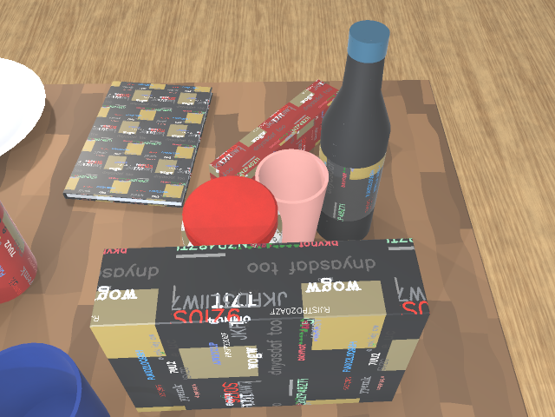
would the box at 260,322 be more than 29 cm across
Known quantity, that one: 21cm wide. No.
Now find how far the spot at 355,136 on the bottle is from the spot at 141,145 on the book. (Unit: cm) Approx. 29 cm.
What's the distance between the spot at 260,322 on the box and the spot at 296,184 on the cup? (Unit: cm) Approx. 20.9 cm.
